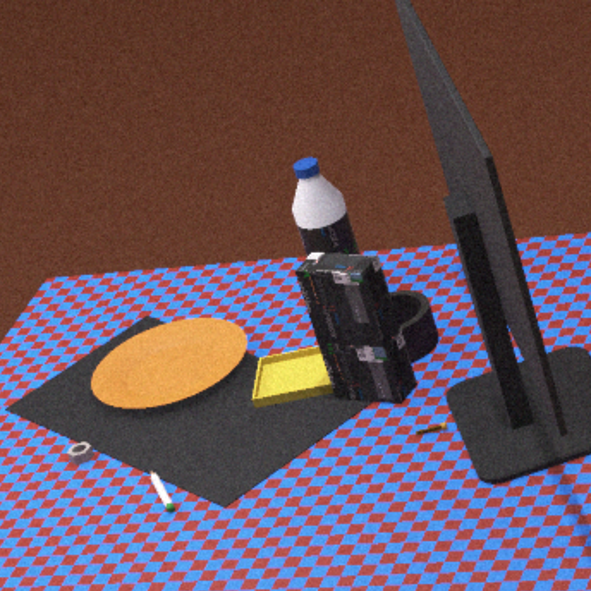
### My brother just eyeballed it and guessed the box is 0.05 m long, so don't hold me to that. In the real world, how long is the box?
About 0.18 m.

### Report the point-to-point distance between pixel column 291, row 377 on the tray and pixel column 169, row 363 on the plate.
approx 0.19 m

